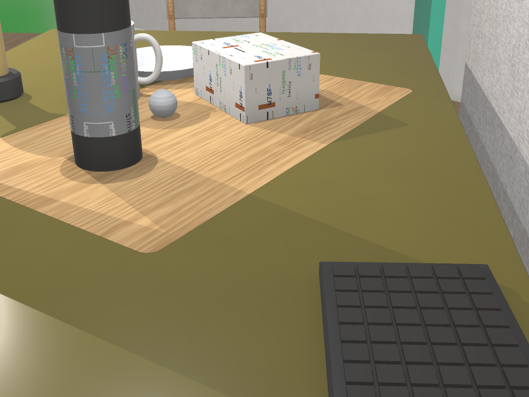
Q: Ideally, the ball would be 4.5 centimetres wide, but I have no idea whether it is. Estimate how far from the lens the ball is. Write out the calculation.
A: Actual size ≈ 3.6 cm
Endpoints: (149, 103), (177, 103)
Apparent size = 177 - 149 = 28 px
Focal length ≈ 660 px
Depth = focal length * actual size / apparent size = 660 * 3.6 / 28 = 84.9 cm
